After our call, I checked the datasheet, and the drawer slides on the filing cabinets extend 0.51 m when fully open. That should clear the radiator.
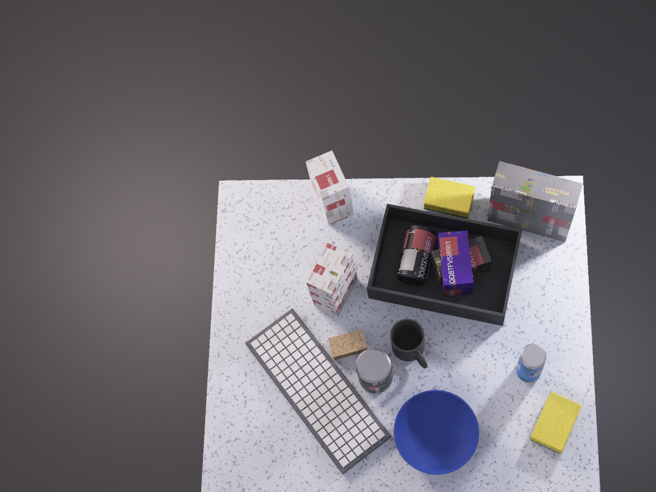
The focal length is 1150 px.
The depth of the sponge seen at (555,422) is 2.4 m.
